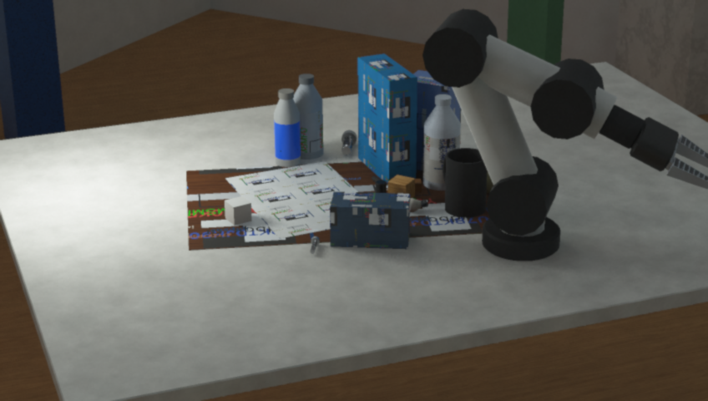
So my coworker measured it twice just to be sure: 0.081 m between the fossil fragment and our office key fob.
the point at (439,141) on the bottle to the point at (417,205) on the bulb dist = 0.14 m.
